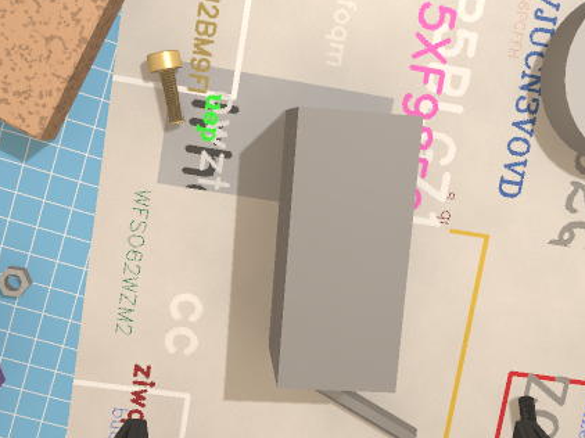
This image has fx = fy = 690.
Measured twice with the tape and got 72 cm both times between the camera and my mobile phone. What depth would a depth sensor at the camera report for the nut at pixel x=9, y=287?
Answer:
24.6 cm
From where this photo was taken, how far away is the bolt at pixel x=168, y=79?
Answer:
23.8 cm
